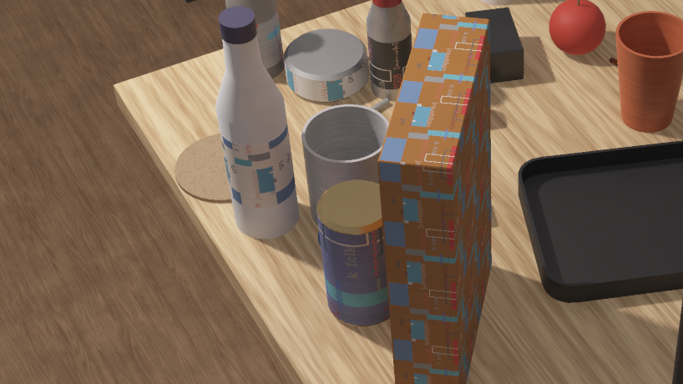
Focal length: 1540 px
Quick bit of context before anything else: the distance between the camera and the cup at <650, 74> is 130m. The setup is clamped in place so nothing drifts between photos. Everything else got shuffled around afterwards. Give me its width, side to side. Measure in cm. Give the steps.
130m can't be right, so I'll go by the picture.
Distance ≈ 149.0 cm
Opposite edges: (618, 63), (682, 79)
Size in the image = √((682 − 618)² + (79 − 63)²) = 66 px
True size = distance × size in the image ÷ focal length = 149.0 × 66 ÷ 1540 = 6.4 cm
